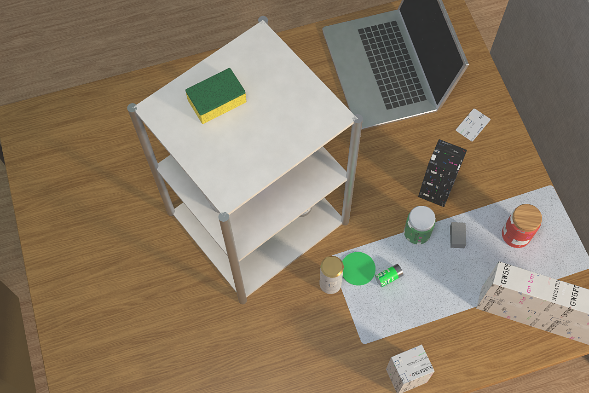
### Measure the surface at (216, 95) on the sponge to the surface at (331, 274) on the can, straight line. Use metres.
~0.54 metres

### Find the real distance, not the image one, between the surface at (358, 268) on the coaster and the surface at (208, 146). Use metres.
~0.62 metres

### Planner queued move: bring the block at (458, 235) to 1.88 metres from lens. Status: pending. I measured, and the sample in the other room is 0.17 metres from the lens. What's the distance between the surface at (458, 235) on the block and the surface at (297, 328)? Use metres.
~0.45 metres

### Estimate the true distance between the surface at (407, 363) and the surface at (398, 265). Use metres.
~0.28 metres

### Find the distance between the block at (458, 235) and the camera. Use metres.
~2.06 metres

